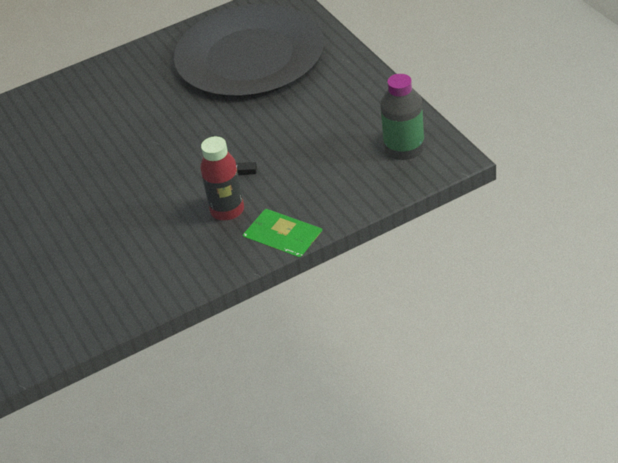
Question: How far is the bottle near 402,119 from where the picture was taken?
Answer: About 1.55 m.

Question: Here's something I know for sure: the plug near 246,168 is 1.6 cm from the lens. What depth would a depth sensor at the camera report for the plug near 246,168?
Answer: Roughly 1.6 m. The 1.6 cm figure must have the wrong number or unit.

